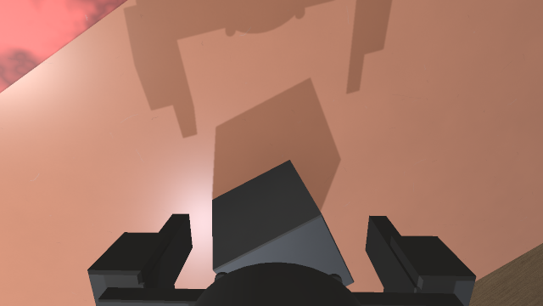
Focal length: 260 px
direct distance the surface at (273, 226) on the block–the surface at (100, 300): 7.9 cm.
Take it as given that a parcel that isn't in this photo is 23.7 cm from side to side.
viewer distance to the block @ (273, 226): 14 cm.
